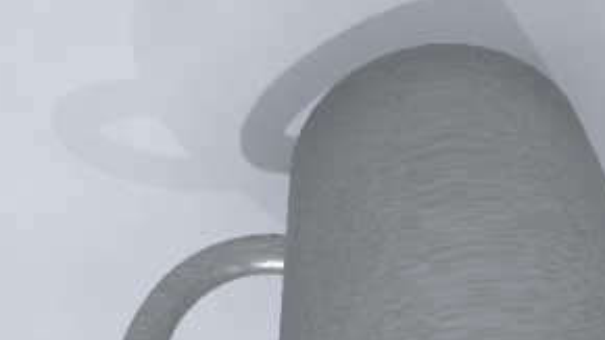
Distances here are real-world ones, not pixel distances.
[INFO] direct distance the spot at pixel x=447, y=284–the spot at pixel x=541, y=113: 71 millimeters
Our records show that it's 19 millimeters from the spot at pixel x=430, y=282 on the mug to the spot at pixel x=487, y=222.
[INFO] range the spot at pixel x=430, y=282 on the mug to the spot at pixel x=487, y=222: 19 millimeters
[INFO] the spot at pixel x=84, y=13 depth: 234 millimeters
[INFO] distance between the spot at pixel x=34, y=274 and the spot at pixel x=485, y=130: 147 millimeters
